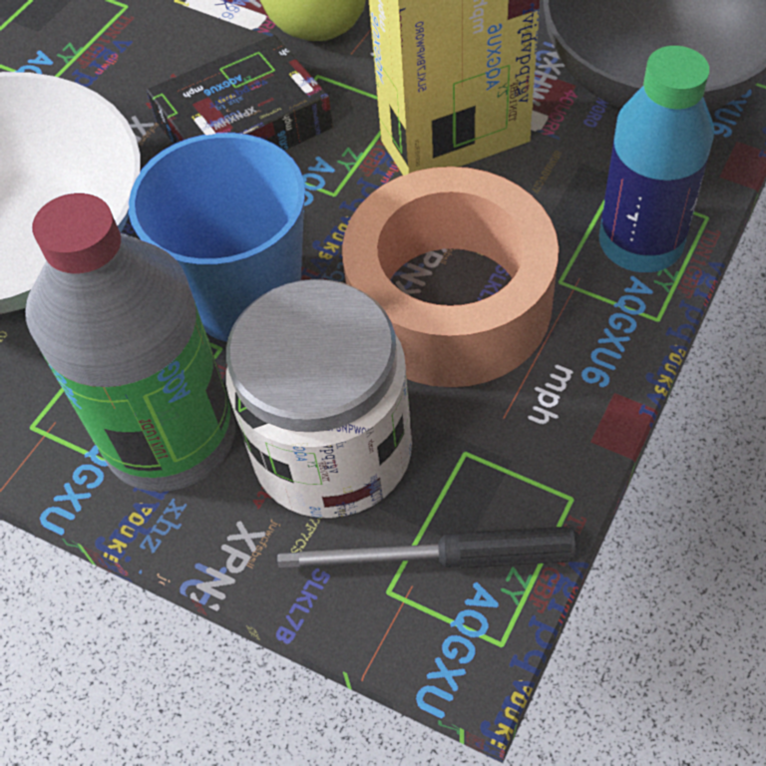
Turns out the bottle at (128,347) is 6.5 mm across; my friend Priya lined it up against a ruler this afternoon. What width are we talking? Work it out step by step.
6.5 mm can't be right, so I'll go by the picture.
Depth ≈ 46.4 cm
Edges: (57, 378), (193, 301)
Size in pixels = √((193 − 57)² + (378 − 301)²) = 156 px
Focal length ≈ 1100 px
True size = depth × size in pixels ÷ focal length = 46.4 × 156 ÷ 1100 = 6.6 cm
